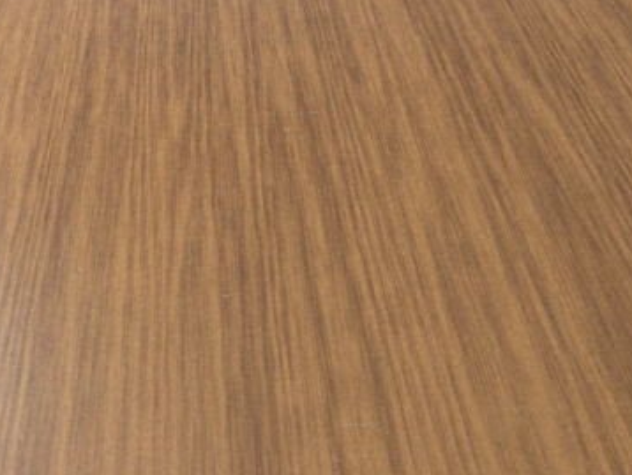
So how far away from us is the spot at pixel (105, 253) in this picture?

24.2cm

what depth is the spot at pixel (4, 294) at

22.7cm

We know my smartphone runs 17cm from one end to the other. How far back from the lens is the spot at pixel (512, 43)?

34.2cm

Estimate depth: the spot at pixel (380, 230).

25.4cm

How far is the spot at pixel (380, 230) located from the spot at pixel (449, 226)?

2.7cm

